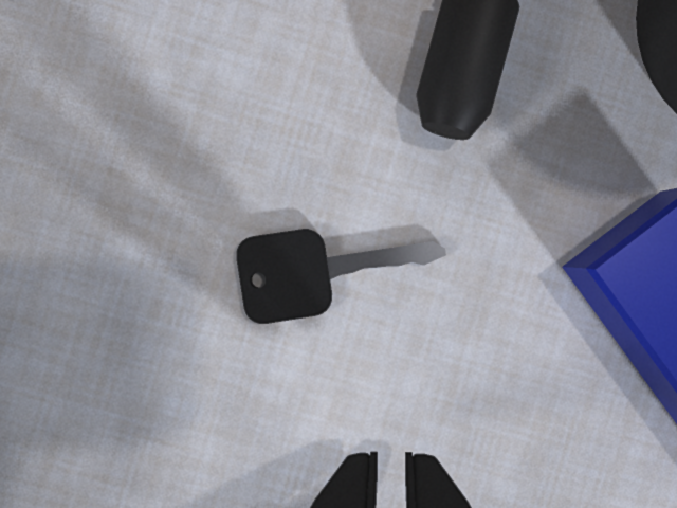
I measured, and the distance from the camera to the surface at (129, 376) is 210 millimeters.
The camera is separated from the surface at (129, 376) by 210 millimeters.
